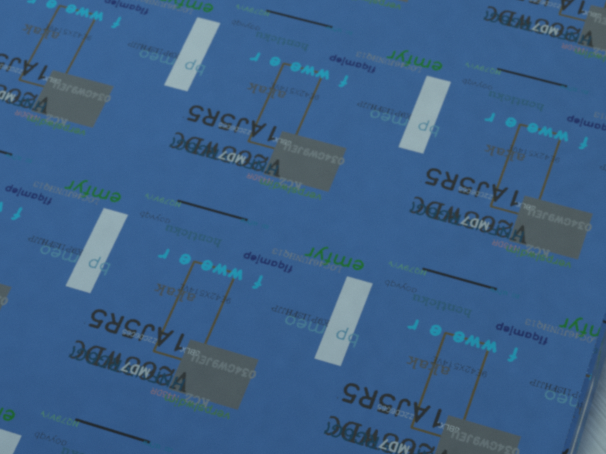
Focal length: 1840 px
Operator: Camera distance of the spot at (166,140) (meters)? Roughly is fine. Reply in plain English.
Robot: It's about 0.4 metres away.
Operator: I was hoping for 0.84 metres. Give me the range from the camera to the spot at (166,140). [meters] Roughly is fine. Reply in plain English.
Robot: The depth is 0.4 metres.
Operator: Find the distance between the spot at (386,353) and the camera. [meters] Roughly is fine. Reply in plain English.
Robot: 0.37 metres from the camera.
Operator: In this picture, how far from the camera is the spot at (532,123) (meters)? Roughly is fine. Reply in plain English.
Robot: That's 0.39 metres.
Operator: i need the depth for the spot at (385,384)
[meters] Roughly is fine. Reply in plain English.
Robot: 0.36 metres from the camera.
